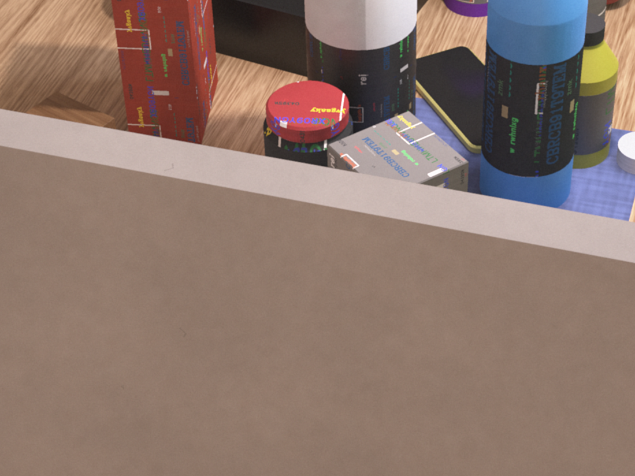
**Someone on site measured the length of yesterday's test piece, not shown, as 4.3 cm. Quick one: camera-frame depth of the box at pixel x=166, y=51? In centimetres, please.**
136.2 cm

